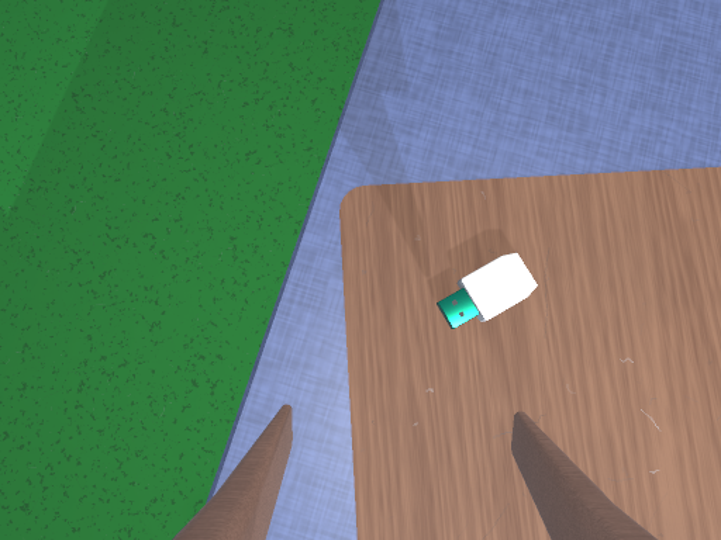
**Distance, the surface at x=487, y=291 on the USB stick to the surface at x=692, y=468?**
About 103 mm.

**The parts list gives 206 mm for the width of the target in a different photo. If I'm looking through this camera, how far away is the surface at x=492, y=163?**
About 199 mm.

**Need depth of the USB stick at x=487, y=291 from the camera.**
About 179 mm.

